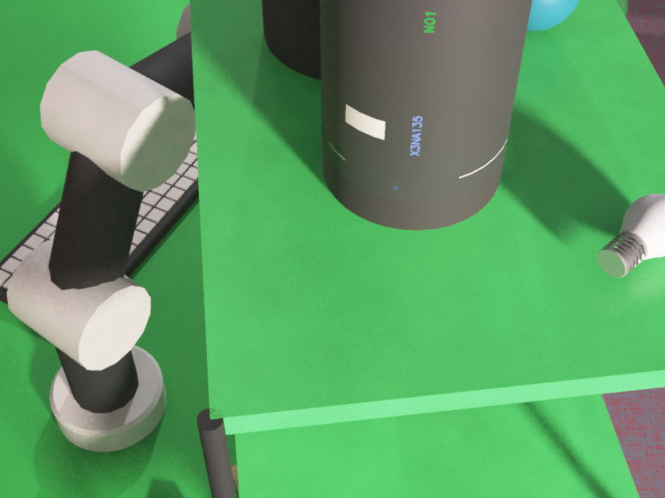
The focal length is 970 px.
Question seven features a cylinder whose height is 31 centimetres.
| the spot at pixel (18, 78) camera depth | 126.9 centimetres |
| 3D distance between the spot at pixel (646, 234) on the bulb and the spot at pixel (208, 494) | 63.5 centimetres |
